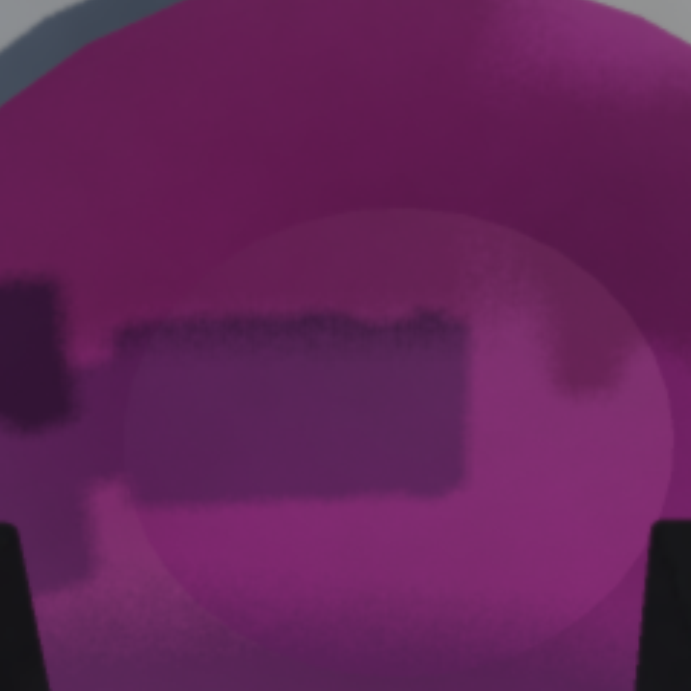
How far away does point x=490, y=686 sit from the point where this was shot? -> Looks like 18.7 centimetres.
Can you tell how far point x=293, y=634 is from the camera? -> The depth is 18.6 centimetres.
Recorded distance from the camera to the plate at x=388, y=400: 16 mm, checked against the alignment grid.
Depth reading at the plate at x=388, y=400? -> I think there's been a mix-up: it looks like 16.5 centimetres, not 16 mm.
